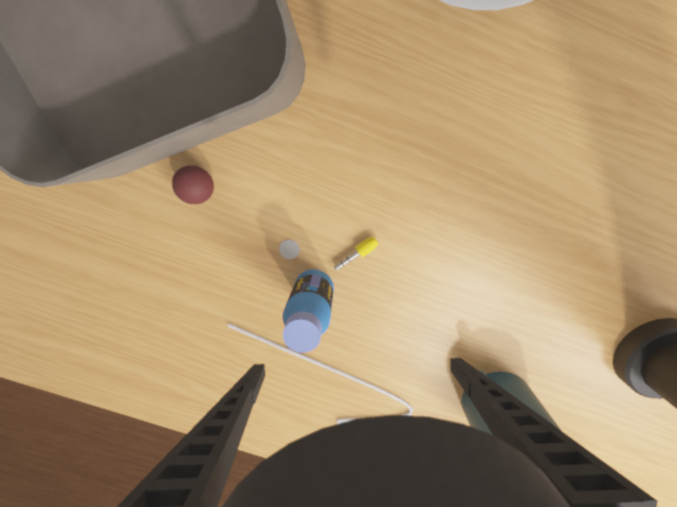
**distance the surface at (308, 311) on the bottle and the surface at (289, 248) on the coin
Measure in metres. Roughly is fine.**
0.09

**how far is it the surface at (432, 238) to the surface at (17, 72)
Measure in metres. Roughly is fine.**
0.4

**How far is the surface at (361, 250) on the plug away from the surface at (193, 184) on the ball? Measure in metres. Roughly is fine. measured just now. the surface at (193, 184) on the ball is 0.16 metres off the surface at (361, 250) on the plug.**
0.16

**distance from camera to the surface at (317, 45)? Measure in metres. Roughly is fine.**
0.27

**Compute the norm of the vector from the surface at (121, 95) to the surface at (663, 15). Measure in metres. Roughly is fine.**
0.45

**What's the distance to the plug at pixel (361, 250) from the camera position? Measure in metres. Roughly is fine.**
0.31

